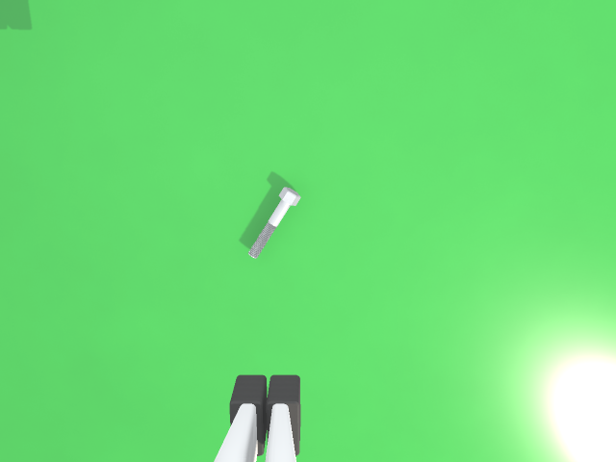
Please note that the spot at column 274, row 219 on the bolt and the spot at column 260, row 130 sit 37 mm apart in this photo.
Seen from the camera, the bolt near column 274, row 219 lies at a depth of 201 mm.
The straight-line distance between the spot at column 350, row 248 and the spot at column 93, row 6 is 140 mm.
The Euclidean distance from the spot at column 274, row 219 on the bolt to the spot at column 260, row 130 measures 37 mm.
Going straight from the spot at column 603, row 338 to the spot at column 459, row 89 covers 131 mm.
